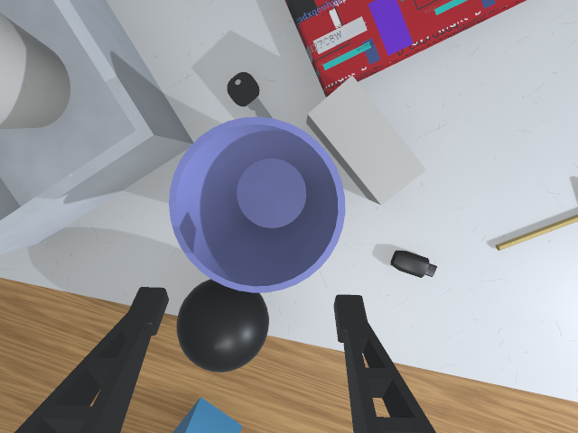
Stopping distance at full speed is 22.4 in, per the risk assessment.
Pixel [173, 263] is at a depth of 8.8 in.
